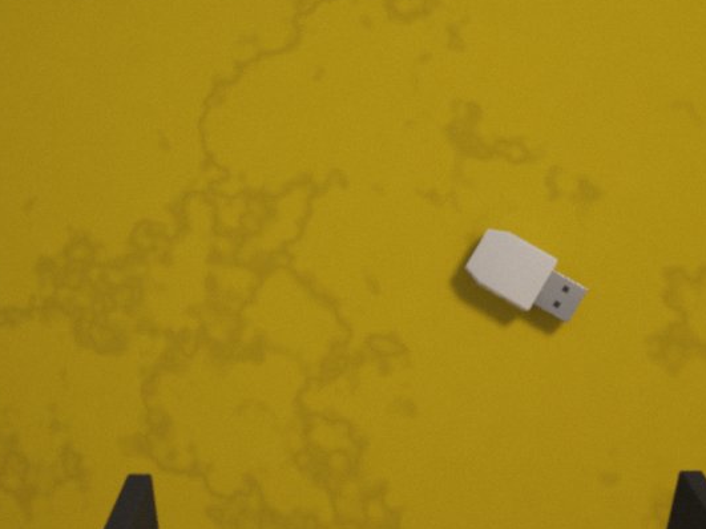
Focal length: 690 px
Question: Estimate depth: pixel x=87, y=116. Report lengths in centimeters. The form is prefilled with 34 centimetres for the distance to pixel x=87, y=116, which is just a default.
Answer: 24.5

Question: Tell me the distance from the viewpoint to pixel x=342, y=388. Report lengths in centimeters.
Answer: 22.2

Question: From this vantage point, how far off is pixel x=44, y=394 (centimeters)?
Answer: 23.9

